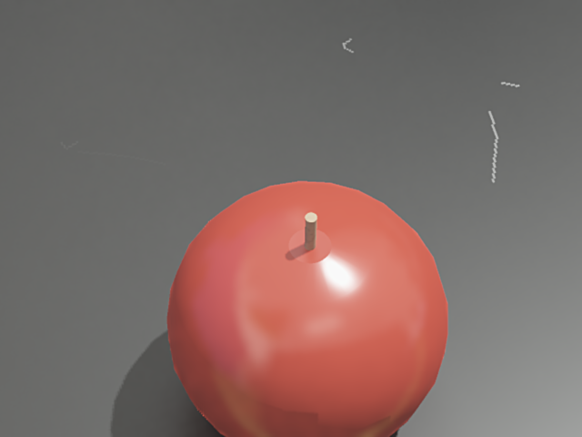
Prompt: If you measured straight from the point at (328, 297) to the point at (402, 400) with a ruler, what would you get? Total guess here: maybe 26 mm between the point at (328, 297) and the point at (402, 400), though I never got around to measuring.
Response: Approximately 30 mm

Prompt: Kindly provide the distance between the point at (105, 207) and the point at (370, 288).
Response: Approximately 107 mm

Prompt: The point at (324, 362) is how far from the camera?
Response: Approximately 333 mm

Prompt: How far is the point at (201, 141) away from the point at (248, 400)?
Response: Approximately 113 mm

